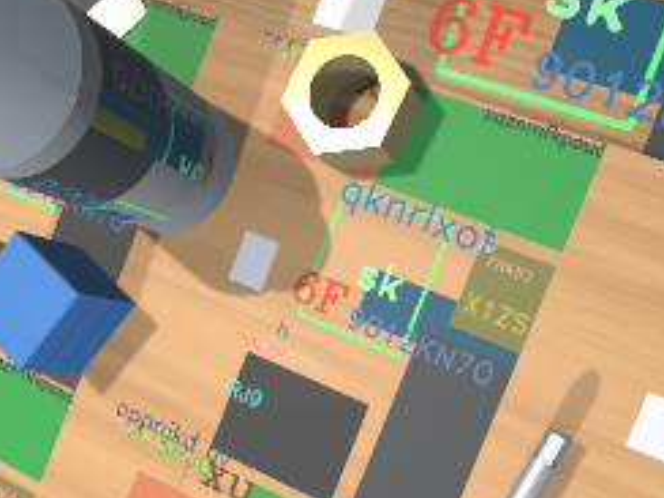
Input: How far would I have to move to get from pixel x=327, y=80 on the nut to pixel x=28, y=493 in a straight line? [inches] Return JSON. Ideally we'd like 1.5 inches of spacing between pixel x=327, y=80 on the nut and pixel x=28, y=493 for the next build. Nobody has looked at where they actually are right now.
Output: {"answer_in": 7.6}
